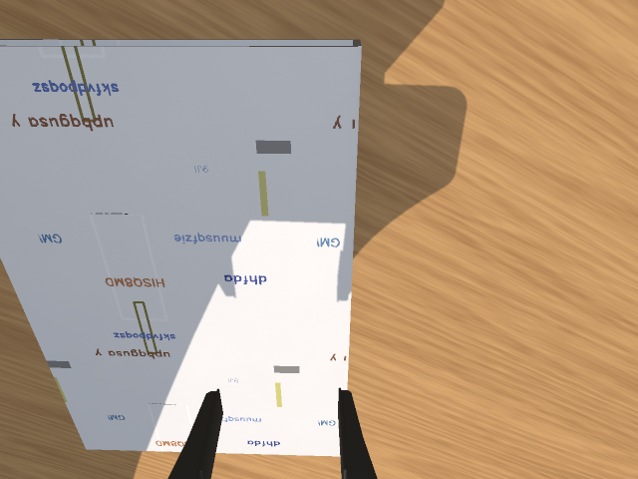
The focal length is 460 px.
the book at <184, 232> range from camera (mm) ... 149
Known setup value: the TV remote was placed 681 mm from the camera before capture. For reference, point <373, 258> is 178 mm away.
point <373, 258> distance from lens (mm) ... 178
